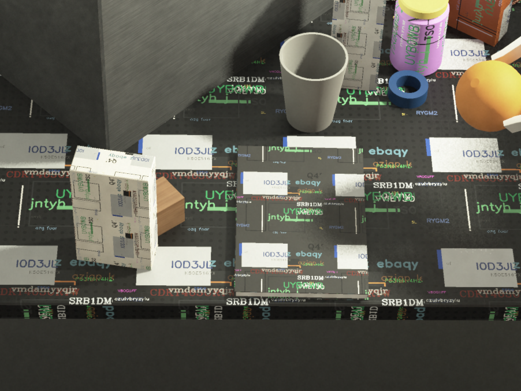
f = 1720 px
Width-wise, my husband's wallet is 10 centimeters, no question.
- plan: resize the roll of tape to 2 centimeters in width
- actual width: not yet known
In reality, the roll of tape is 5 centimeters wide.
